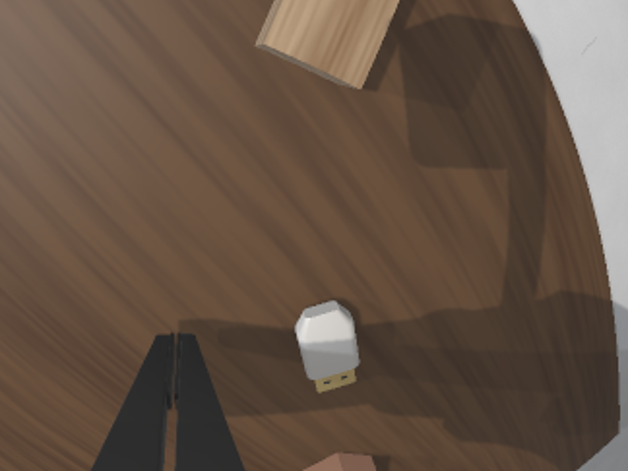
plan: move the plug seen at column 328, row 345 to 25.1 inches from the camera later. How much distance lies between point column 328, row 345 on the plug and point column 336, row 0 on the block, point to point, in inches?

3.9 inches

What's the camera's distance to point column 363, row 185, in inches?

4.9 inches

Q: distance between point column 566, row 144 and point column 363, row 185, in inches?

3.3 inches

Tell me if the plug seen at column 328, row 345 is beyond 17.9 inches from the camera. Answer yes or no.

No

